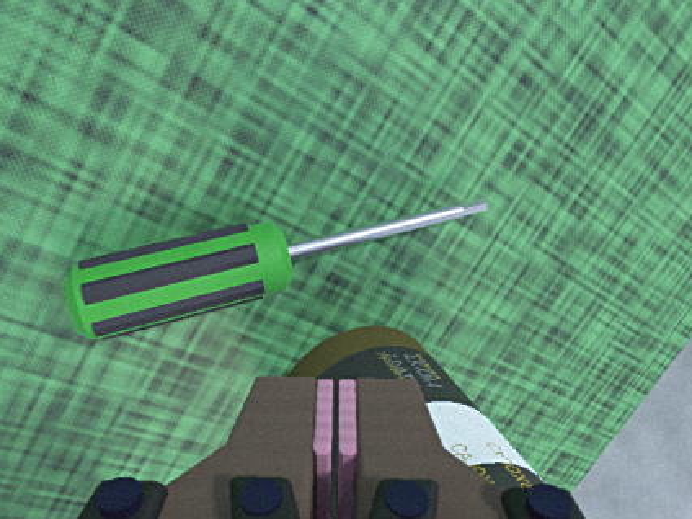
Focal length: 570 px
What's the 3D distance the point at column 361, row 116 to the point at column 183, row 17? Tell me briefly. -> The distance is about 61 mm.
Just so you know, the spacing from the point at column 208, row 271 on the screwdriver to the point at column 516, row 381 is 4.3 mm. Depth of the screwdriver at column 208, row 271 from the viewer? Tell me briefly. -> It's roughly 163 mm from the lens.
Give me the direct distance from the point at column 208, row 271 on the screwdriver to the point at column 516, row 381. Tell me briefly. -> 4.3 mm can't be right. It looks like about 162 mm.
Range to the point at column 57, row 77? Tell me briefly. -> It's about 151 mm away.
